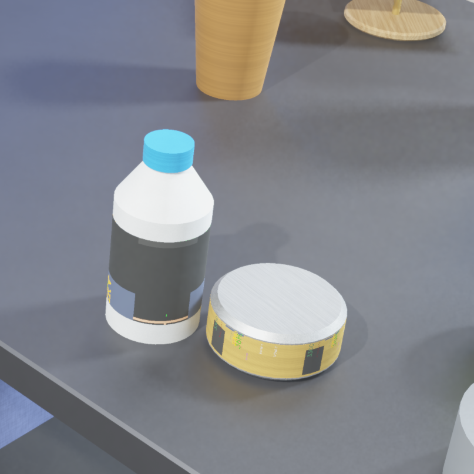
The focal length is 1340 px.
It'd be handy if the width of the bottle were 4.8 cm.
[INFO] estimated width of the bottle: 5.9 cm.
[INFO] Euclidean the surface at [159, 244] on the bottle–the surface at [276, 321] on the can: 8.5 cm.
